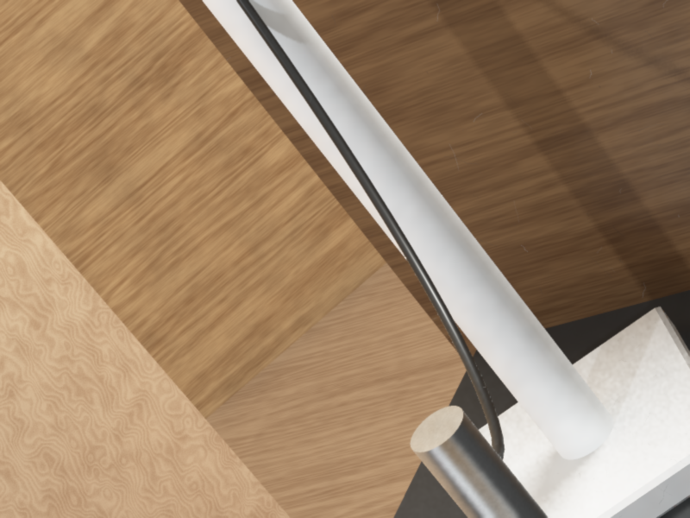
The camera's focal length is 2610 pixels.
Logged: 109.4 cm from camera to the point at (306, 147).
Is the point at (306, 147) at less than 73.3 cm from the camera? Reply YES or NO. NO
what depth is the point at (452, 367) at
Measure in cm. 286.5 cm
